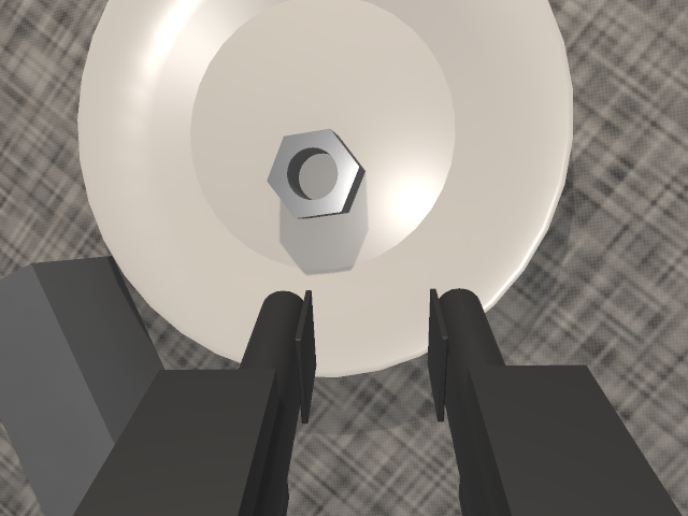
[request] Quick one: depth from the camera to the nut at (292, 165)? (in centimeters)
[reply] 25.6
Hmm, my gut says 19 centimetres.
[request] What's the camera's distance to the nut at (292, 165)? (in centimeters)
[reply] 25.6
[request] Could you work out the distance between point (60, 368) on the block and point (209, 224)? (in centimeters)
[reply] 9.4
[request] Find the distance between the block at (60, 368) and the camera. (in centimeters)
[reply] 24
